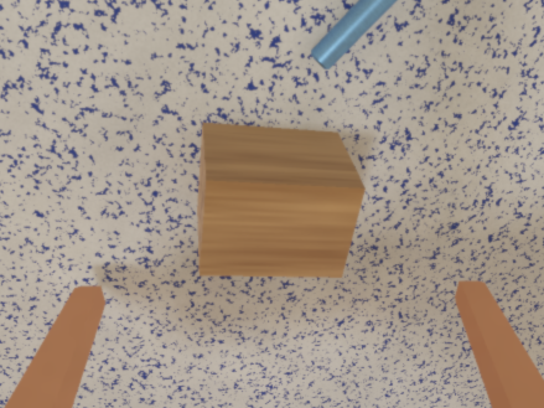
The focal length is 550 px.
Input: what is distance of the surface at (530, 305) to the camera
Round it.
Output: 22 cm
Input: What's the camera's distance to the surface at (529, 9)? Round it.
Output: 15 cm
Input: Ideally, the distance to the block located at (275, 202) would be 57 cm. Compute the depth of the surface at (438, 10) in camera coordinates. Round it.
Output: 15 cm
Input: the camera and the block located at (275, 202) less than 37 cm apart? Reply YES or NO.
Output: YES
